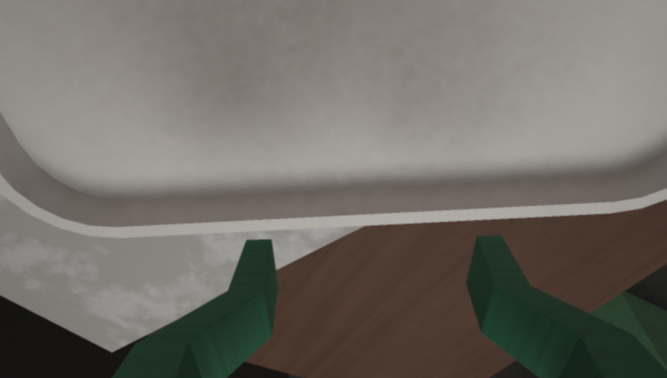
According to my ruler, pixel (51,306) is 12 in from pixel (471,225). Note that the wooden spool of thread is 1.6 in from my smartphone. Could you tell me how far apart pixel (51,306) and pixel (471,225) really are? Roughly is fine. 12 in
